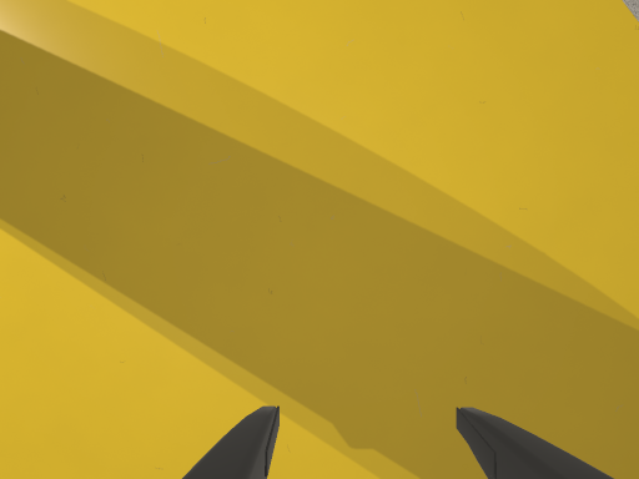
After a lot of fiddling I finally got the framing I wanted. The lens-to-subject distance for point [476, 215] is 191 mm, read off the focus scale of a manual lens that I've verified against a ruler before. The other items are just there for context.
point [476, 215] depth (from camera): 191 mm
